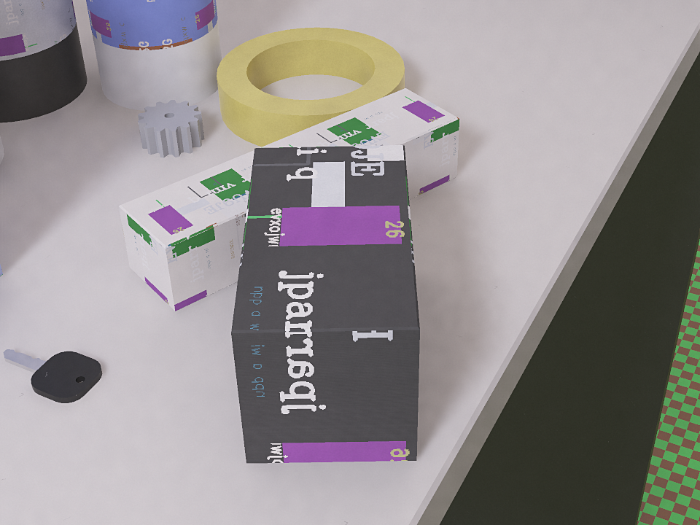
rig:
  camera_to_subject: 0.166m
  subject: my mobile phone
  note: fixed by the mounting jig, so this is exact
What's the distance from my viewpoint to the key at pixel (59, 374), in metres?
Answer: 0.461m.
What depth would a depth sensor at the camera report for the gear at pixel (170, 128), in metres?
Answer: 0.597m.
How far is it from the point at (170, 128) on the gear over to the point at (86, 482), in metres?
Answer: 0.24m.
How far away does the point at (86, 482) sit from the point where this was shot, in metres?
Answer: 0.417m.
